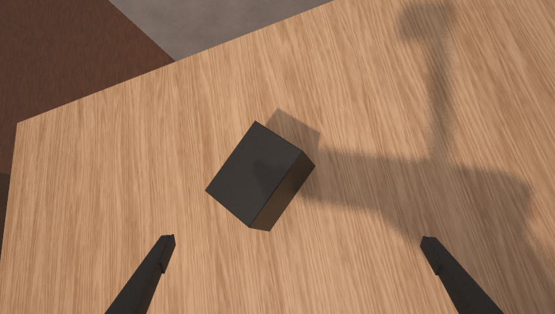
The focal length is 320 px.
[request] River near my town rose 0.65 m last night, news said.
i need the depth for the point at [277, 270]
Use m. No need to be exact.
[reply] 0.25
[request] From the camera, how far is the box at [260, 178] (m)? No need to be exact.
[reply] 0.22
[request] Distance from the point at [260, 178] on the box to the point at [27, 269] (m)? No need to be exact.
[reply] 0.28
